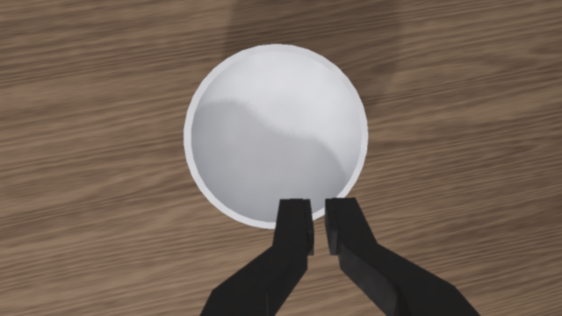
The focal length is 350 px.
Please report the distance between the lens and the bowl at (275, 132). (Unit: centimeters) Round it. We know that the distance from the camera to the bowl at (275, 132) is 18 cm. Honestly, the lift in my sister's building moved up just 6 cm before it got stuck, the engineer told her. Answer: 18 cm.
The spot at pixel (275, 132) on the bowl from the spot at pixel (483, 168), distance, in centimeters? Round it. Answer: 12 cm.
